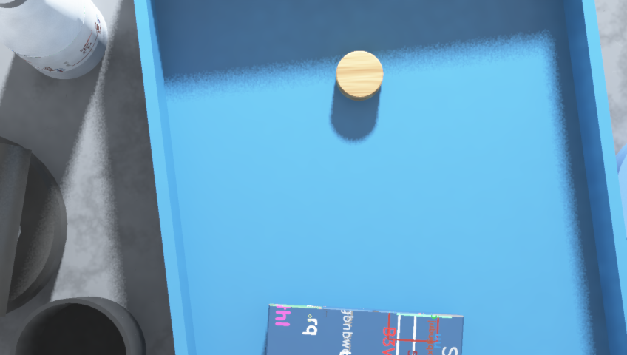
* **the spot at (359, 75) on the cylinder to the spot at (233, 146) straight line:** 0.1 m
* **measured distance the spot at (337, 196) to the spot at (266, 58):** 0.11 m
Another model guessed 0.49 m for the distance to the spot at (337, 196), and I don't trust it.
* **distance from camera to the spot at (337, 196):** 1.14 m
